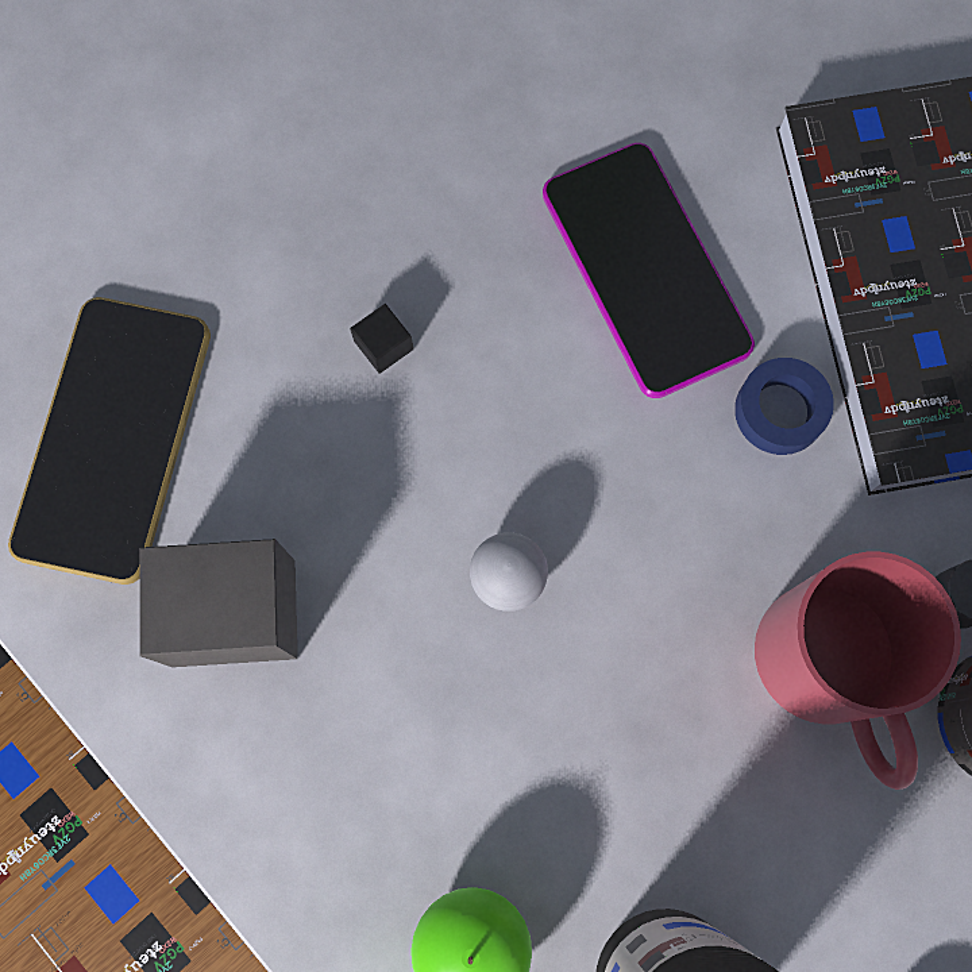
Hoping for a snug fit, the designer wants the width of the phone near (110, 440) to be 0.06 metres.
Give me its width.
0.078 metres
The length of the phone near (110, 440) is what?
0.159 metres
